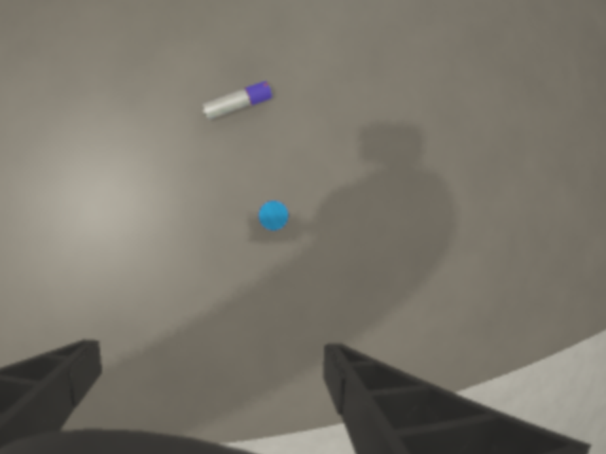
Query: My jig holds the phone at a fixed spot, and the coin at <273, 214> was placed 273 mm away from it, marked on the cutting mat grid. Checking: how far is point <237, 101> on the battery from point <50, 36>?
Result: Straight line: 146 mm.
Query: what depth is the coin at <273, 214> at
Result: 273 mm from the camera.
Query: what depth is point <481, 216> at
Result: That's 306 mm.
